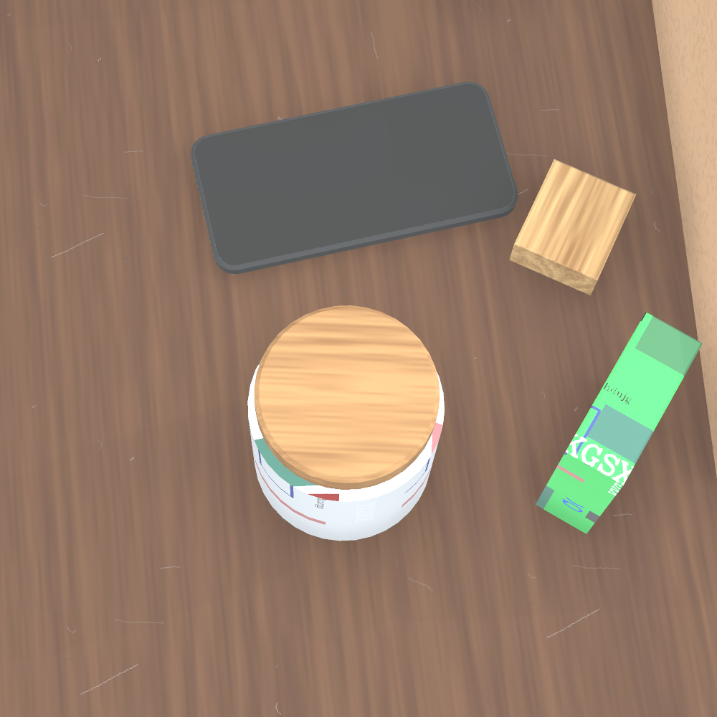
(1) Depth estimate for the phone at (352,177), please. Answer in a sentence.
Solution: I'd estimate 0.774m.
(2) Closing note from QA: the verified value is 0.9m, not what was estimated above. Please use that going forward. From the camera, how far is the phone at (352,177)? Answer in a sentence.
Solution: It's 0.9m.
